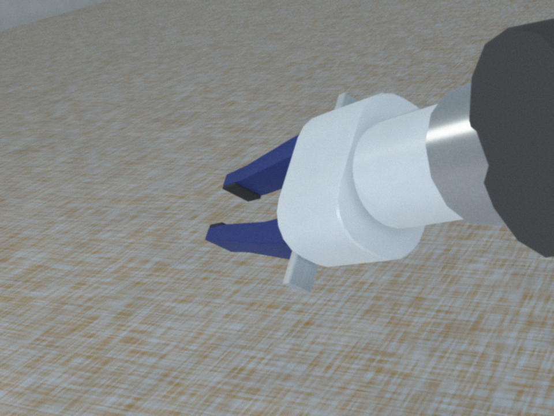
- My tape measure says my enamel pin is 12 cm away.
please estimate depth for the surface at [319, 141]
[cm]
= 40.8
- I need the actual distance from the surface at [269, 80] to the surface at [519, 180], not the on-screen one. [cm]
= 207.3
